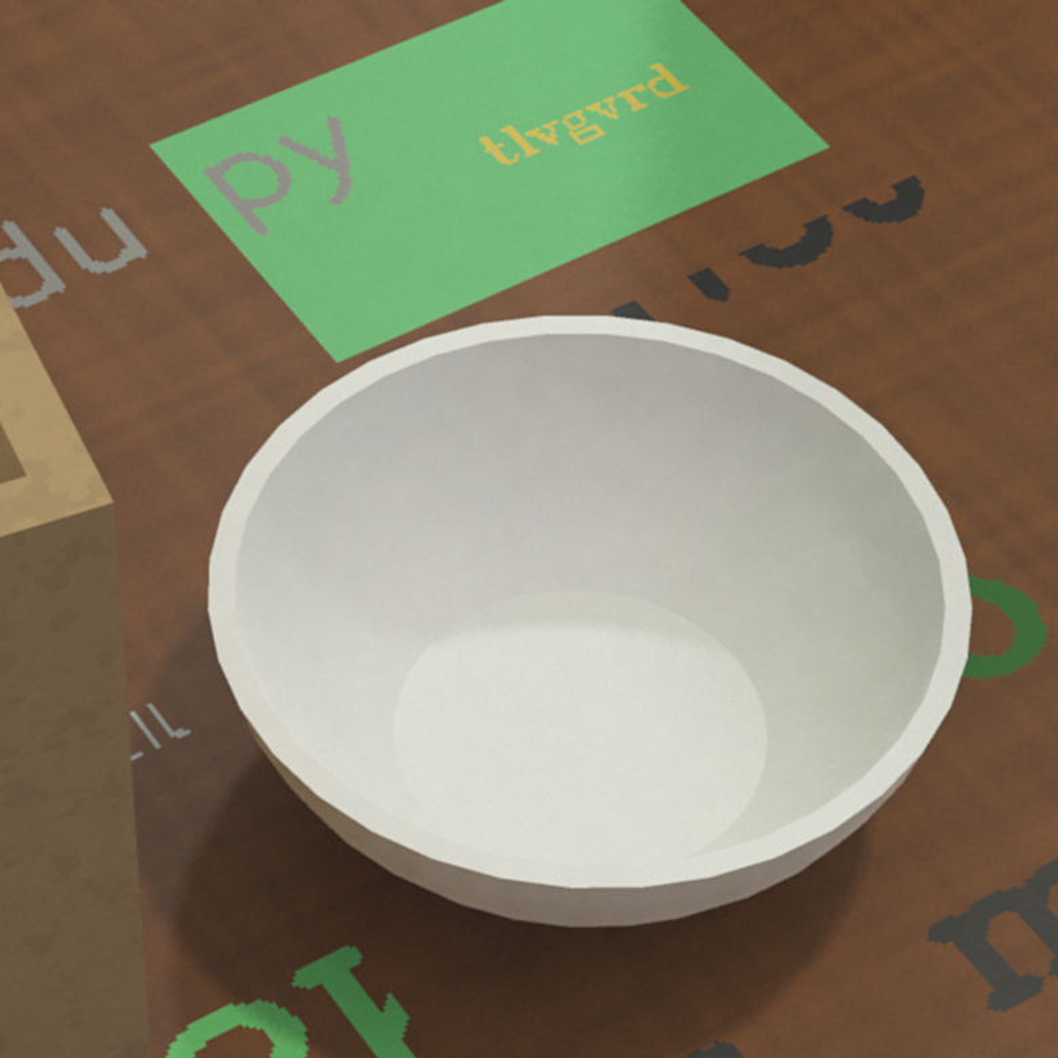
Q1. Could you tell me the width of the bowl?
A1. 8.6 centimeters.

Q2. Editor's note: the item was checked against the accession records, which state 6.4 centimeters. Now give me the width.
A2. 6.4 centimeters.

